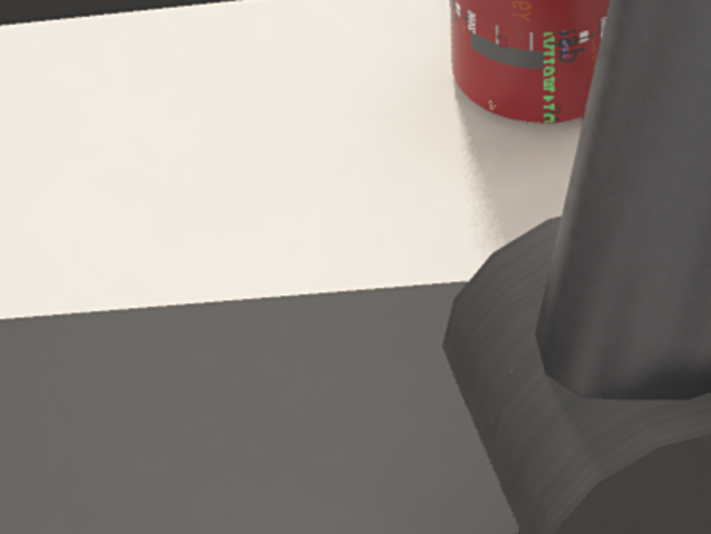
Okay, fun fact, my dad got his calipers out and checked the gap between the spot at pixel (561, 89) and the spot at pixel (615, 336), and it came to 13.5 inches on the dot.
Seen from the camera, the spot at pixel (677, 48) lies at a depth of 30.2 inches.
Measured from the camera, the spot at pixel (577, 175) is 32.6 inches away.
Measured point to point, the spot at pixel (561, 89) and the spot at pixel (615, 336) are 13.5 inches apart.
